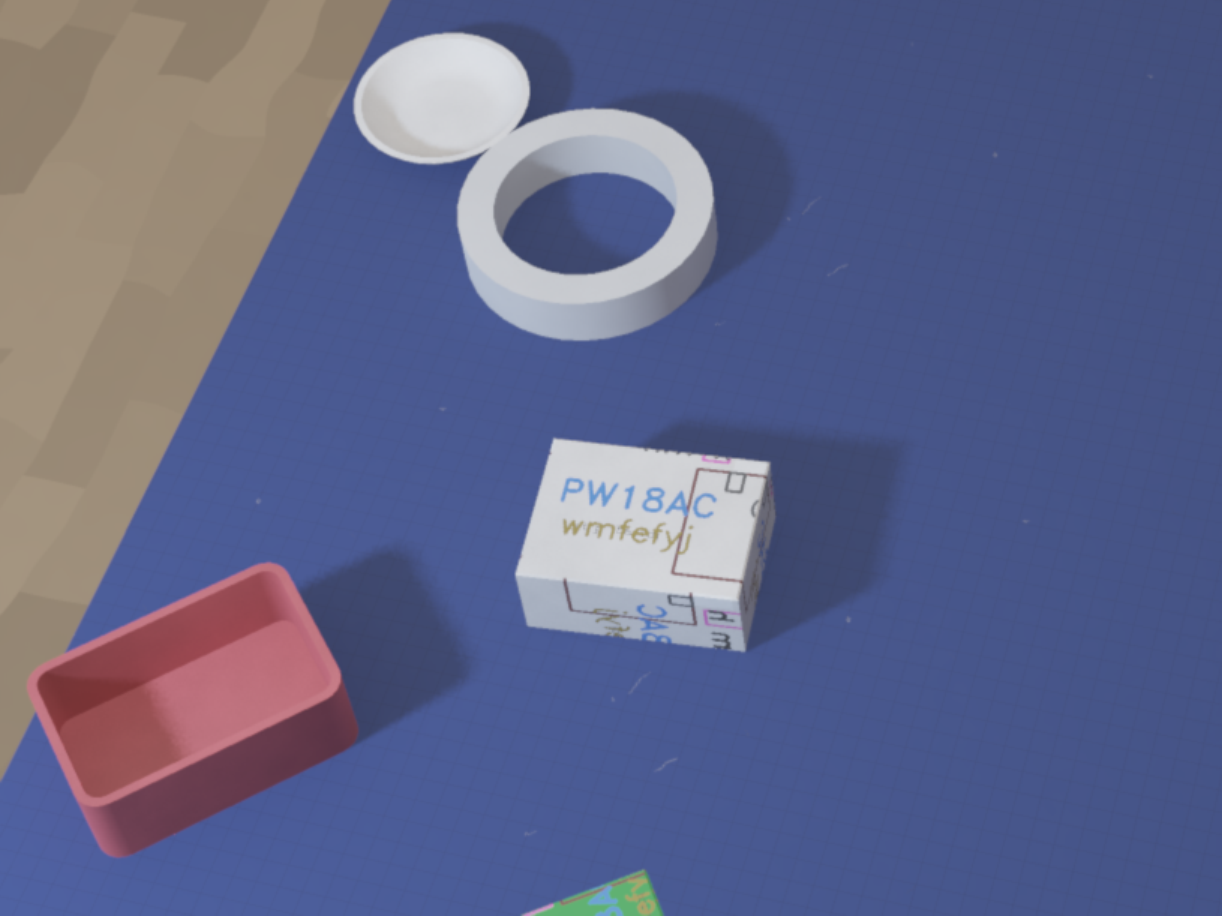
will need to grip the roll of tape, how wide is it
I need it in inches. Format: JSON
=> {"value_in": 4.1}
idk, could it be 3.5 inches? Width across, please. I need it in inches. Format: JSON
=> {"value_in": 4.1}
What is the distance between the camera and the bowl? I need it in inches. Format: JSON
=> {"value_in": 52.6}
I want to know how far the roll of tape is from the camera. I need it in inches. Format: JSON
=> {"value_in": 48.9}
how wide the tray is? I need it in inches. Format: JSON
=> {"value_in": 4.2}
